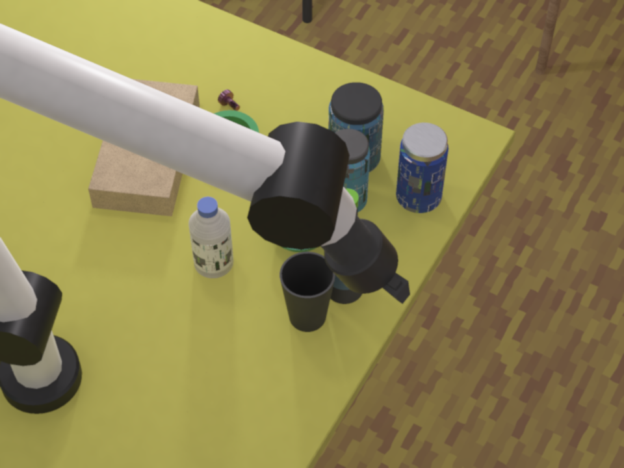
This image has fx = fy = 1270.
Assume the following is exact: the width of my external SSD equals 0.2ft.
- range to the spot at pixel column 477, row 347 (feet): 9.7
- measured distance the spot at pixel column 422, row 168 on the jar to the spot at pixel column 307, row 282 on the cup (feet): 0.8
